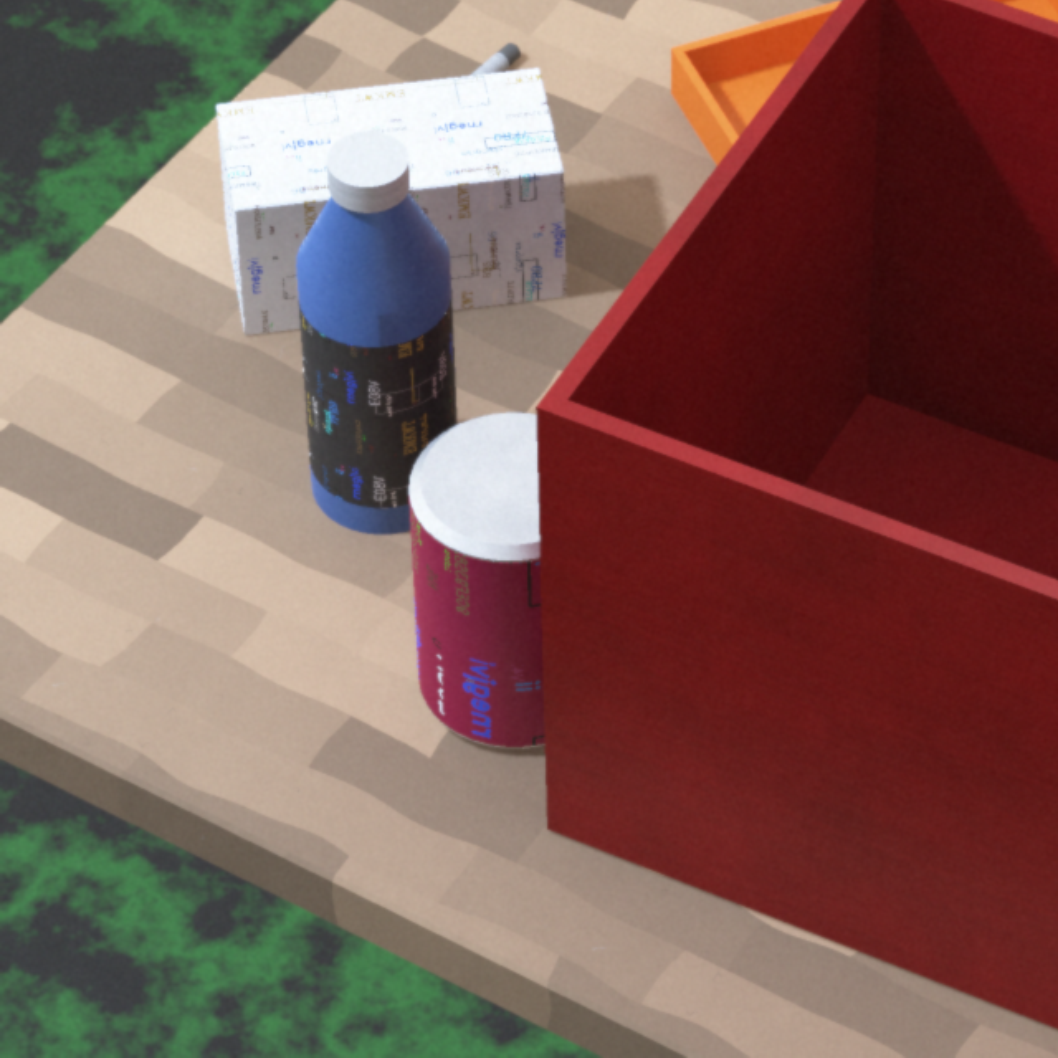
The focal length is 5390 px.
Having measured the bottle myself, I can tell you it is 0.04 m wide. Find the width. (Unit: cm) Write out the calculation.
Real size ≈ 4.0 cm (as stated)
Answer: 4.0 cm
